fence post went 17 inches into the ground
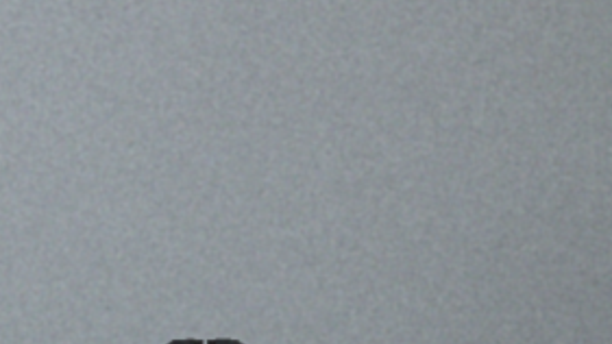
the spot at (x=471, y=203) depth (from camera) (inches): 10.2
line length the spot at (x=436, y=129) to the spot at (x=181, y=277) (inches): 3.7
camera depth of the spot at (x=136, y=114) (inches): 9.6
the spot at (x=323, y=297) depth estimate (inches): 10.2
